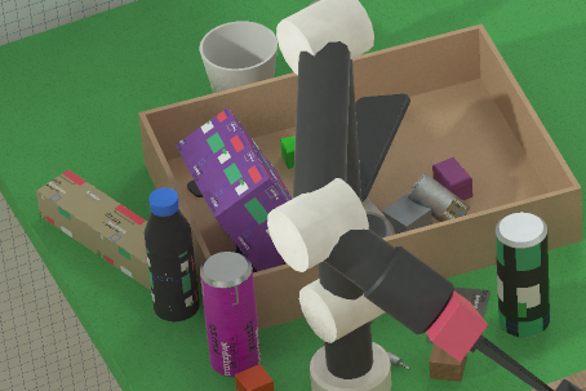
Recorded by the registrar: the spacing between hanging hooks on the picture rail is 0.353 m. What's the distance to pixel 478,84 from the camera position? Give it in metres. around 3.88 m
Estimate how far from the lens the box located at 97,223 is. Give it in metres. around 3.7 m
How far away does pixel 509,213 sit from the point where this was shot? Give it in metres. around 3.62 m
